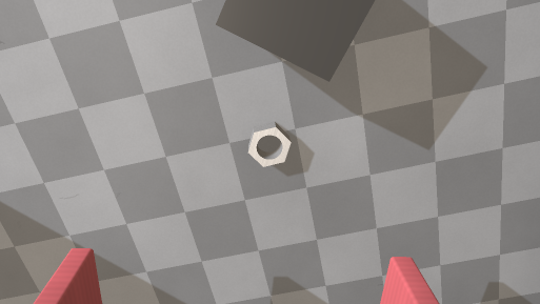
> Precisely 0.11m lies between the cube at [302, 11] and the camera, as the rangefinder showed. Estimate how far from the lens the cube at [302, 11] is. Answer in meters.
0.11m
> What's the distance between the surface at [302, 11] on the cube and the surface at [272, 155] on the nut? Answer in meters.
0.07m
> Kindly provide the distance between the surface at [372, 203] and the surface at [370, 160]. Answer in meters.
0.02m
